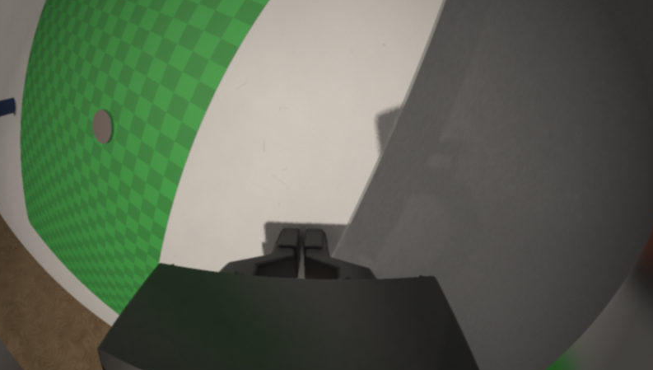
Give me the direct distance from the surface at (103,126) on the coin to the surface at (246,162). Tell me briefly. Close to 0.099 m.
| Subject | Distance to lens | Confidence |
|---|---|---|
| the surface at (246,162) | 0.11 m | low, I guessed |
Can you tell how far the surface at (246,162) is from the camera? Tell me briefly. 0.109 m from the camera.
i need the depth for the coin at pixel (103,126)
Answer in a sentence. The coin at pixel (103,126) sits about 0.1 m away.
